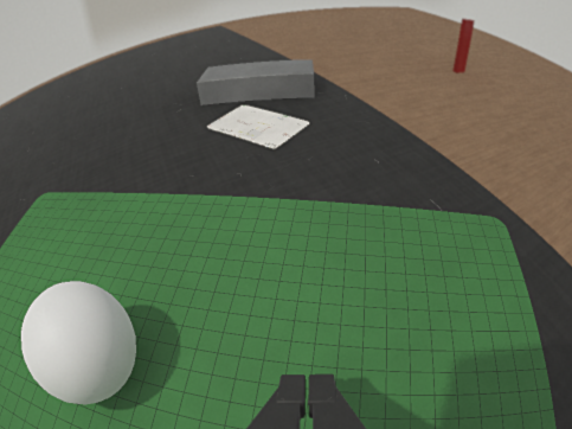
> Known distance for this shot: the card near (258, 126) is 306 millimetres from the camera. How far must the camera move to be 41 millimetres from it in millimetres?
265 millimetres
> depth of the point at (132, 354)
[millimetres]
127 millimetres
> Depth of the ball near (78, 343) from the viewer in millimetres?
104 millimetres
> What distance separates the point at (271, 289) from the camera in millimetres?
175 millimetres
